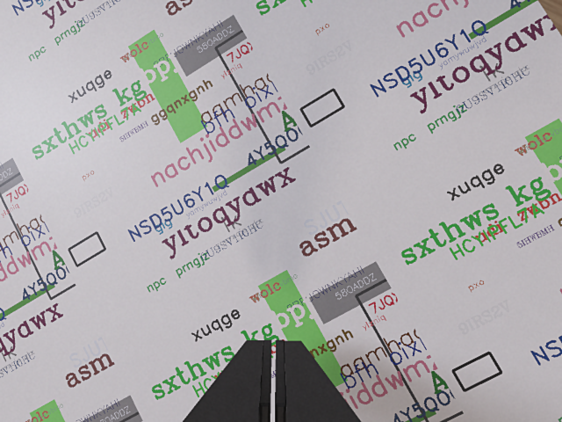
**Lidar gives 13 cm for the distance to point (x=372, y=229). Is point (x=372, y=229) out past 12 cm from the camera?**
yep

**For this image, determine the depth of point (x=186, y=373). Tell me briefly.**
The distance from the camera to point (x=186, y=373) is 13.7 cm.

